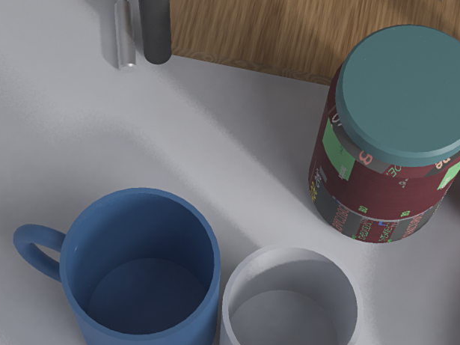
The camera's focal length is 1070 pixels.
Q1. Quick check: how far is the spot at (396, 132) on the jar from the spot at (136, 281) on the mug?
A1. 183 mm

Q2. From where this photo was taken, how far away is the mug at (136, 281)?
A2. 622 mm

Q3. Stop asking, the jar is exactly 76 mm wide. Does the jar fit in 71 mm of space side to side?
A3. No

